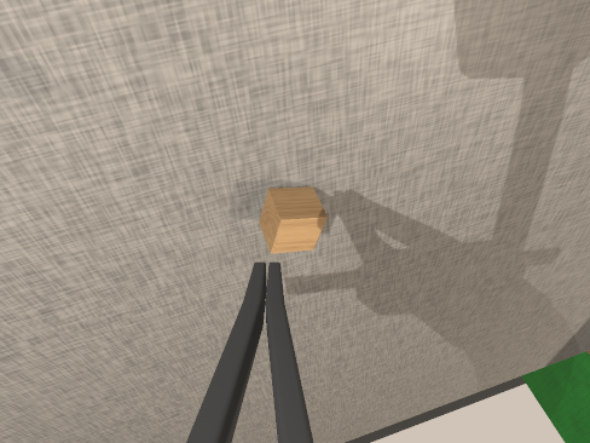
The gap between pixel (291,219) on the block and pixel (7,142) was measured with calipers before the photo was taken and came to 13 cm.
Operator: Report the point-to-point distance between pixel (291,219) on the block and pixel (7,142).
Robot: 13 cm.
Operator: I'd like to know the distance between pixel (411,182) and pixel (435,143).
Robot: Approx. 3 cm.
